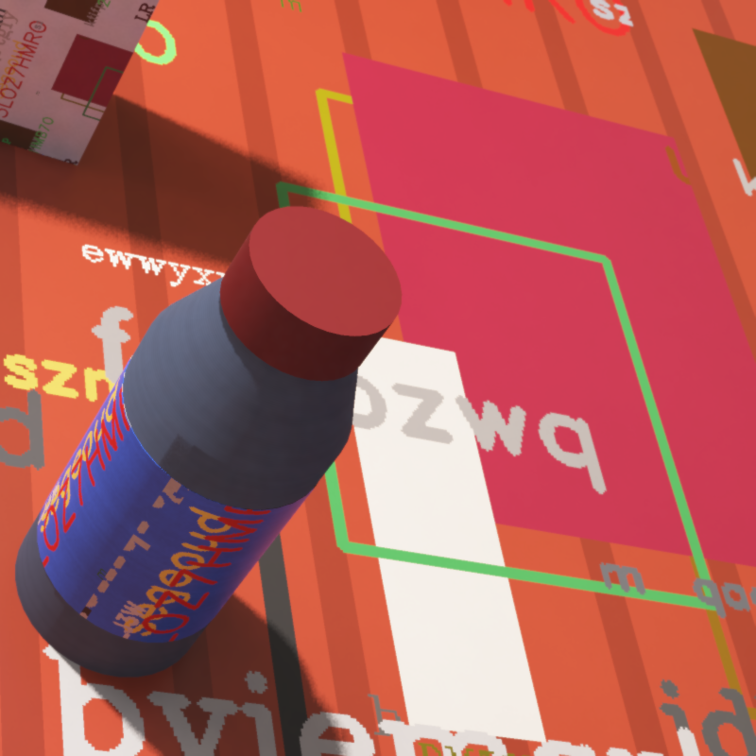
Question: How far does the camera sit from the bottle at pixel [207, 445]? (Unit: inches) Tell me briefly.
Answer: Its depth is about 13.3 inches.

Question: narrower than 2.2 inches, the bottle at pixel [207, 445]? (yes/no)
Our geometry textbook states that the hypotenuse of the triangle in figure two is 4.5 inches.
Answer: yes

